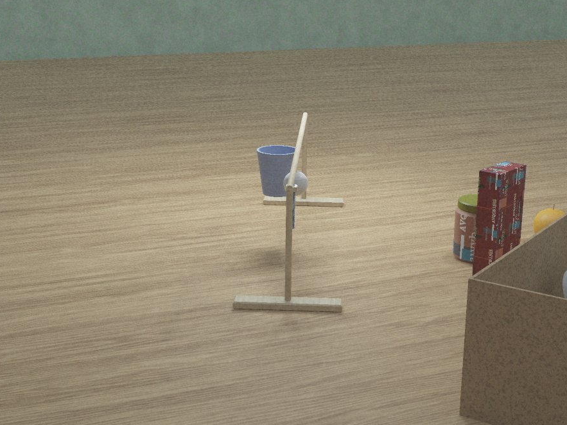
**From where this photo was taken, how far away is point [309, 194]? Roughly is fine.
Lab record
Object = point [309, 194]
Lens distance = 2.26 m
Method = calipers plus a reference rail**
2.26 m

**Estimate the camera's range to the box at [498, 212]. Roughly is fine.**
1.66 m

